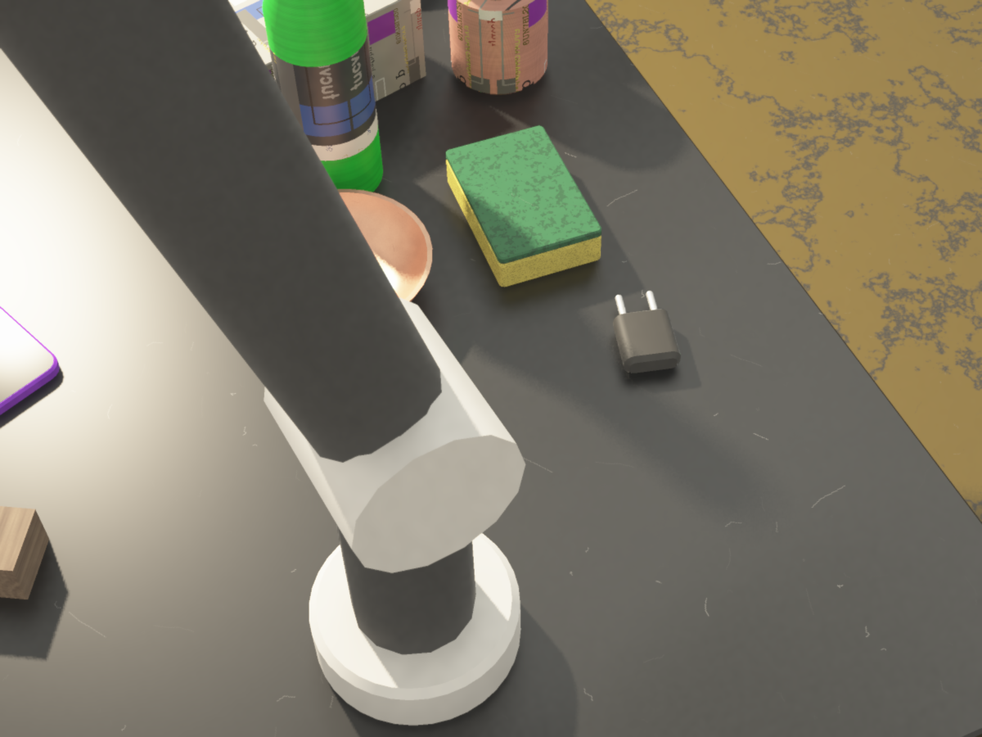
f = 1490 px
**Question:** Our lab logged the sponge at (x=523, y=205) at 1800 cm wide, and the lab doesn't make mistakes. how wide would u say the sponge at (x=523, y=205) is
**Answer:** That 1800 cm doesn't fit this picture. I'd estimate 7.2 cm.

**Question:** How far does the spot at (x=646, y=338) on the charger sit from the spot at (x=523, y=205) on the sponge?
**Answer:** 12.2 cm.

